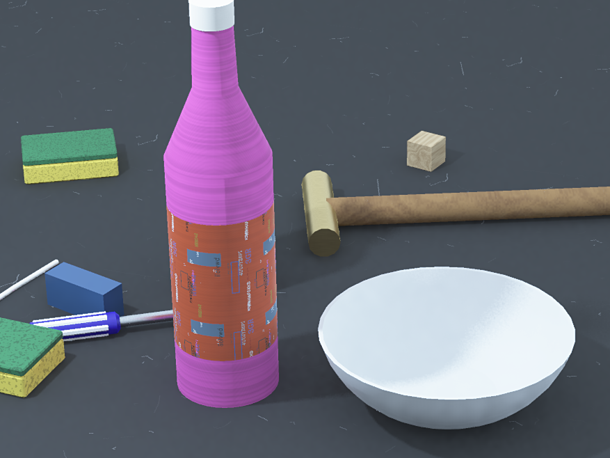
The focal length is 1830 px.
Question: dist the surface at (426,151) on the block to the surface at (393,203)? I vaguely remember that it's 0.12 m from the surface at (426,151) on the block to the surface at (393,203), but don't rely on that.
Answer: 0.11 m

